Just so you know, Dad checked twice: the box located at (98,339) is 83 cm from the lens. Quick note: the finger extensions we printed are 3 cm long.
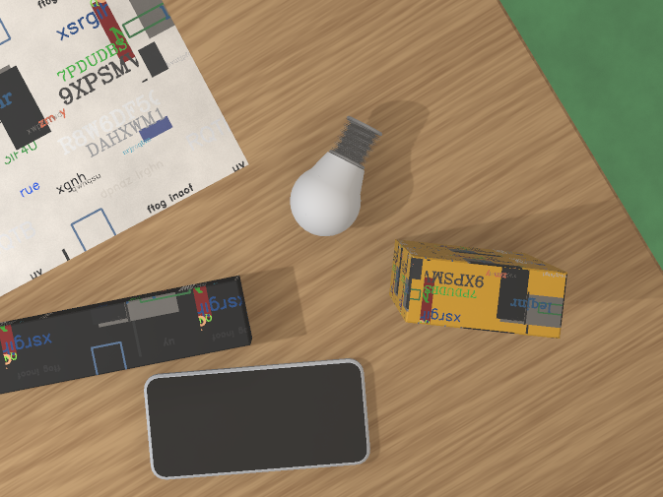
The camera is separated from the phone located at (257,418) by 86 cm.
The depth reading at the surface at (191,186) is 86 cm.
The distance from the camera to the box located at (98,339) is 83 cm.
